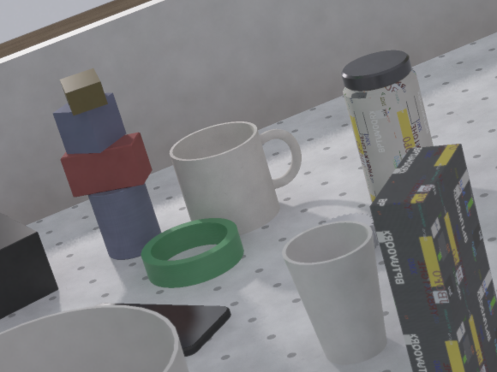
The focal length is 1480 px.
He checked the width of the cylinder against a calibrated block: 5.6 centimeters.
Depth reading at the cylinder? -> 145.4 centimeters
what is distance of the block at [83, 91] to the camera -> 139.8 centimeters
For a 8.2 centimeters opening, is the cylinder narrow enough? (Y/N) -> Y
